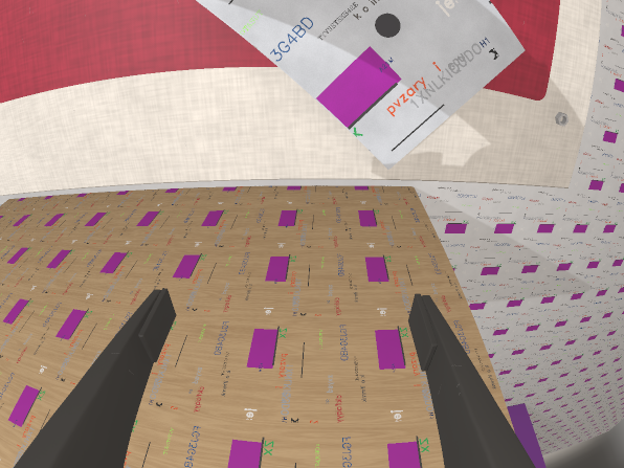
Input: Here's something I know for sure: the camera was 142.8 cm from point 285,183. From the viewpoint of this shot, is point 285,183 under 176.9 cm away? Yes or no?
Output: Yes.
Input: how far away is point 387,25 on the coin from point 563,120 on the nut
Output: 27.3 cm.
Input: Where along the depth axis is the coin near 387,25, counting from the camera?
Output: 26.6 cm.
